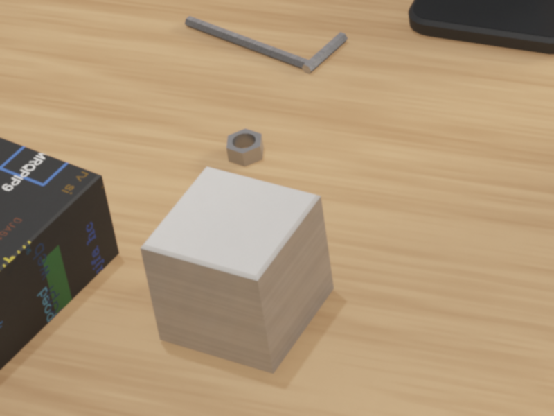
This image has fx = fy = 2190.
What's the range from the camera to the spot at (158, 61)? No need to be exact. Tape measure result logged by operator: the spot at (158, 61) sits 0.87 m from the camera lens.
0.87 m

